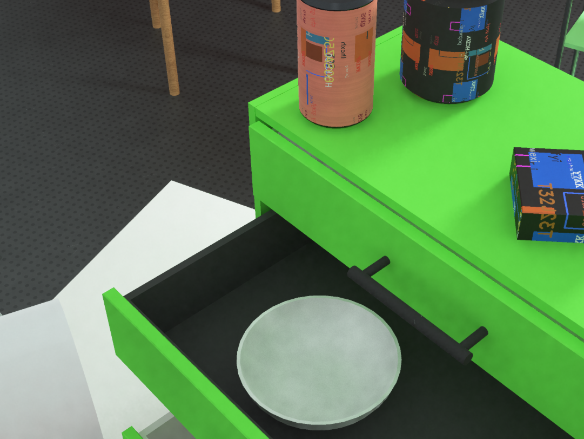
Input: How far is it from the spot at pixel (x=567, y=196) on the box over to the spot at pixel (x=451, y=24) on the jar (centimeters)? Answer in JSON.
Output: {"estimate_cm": 18.2}
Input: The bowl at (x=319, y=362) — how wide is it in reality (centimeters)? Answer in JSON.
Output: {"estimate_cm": 14.1}
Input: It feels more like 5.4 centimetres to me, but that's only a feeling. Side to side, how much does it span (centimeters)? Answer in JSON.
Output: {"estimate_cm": 14.1}
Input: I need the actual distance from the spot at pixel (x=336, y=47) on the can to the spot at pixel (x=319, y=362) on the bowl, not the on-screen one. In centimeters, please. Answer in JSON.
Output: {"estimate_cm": 28.8}
